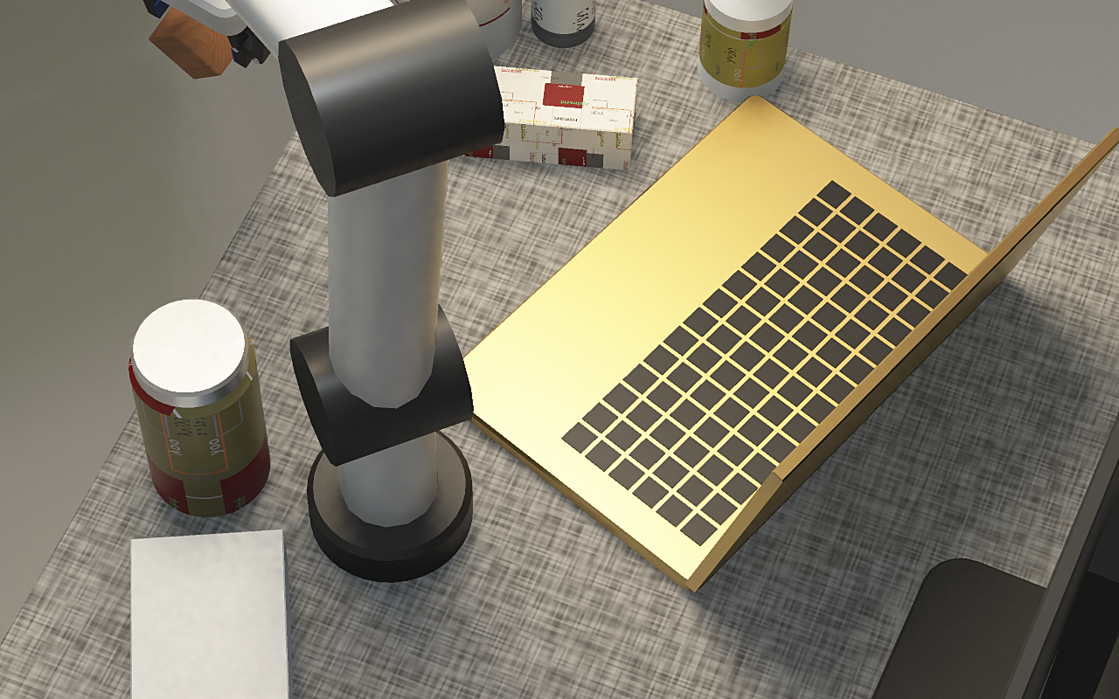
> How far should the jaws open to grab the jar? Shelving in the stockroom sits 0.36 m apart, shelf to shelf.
0.07 m
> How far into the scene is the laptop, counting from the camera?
1.73 m
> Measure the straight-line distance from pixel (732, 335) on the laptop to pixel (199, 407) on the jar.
0.35 m
